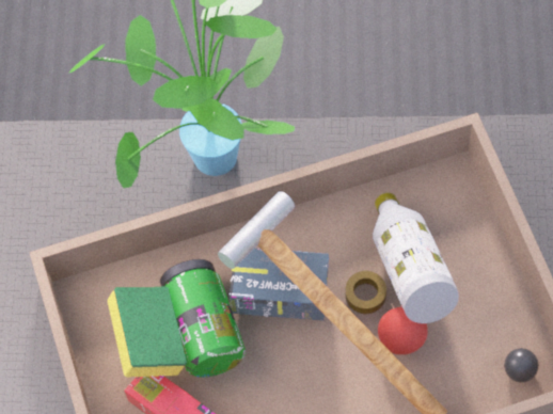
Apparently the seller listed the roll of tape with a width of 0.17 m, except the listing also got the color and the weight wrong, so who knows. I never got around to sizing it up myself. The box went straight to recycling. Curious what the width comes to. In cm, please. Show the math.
Depth ~ 187.1 cm
Edge pixels: (345, 292), (385, 292)
Apparent span = 385 - 345 = 40 px
Focal length ~ 1480 px
Real span = depth * apparent span / focal length = 187.1 * 40 / 1480 = 5.1 cm
